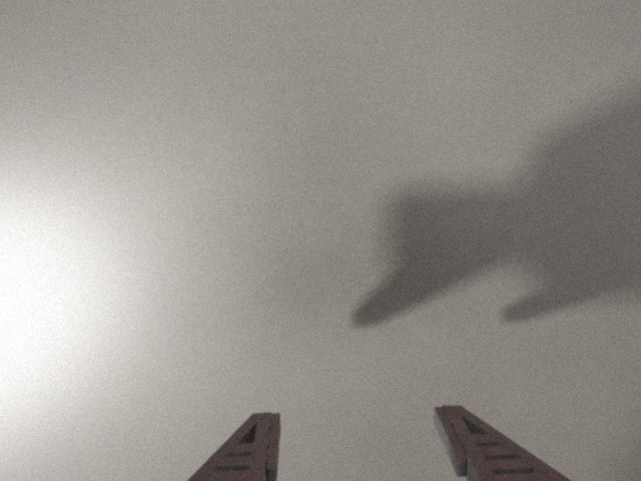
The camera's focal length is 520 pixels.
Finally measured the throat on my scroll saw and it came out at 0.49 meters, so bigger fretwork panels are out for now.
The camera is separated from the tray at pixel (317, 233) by 0.14 meters.
